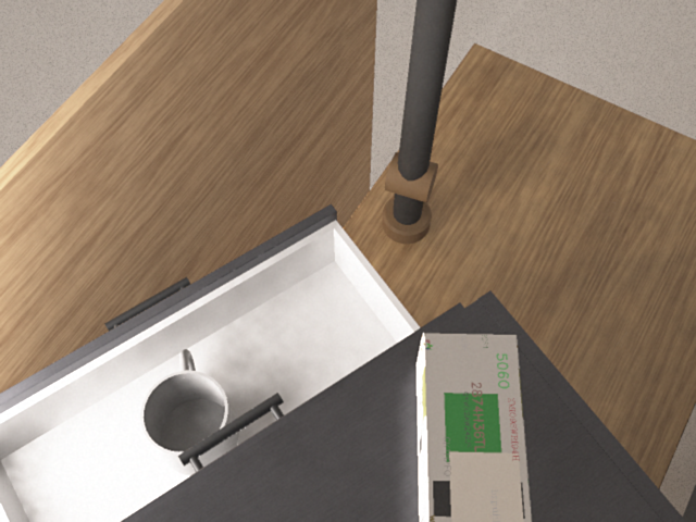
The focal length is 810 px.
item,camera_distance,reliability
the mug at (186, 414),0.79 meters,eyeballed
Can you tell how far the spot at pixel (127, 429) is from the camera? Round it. I'd say 0.88 meters.
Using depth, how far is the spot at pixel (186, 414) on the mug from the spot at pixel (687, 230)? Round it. About 0.85 meters, straight-line.
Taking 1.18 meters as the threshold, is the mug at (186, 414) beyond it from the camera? no
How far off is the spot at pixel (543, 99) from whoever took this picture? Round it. Depth: 1.41 meters.
